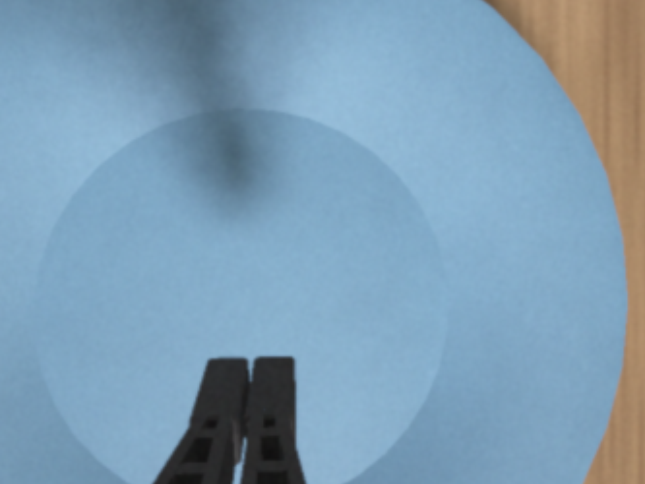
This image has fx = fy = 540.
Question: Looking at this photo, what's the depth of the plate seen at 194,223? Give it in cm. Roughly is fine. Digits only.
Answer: 14

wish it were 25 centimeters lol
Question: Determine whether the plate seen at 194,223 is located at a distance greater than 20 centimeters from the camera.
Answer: No.

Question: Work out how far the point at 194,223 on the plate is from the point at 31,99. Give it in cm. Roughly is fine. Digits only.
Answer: 5

